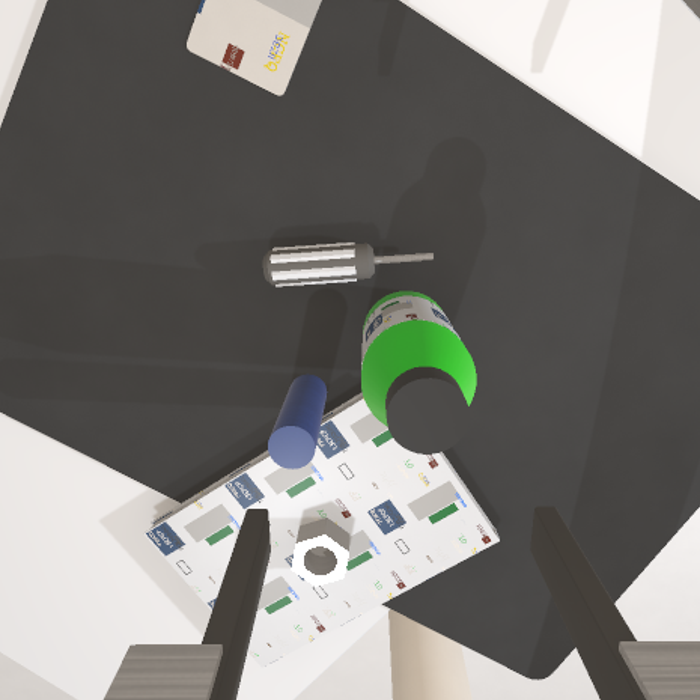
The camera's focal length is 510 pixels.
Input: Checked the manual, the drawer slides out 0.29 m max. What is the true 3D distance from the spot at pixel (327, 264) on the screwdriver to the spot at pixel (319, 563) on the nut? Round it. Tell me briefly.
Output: It's about 0.19 m.
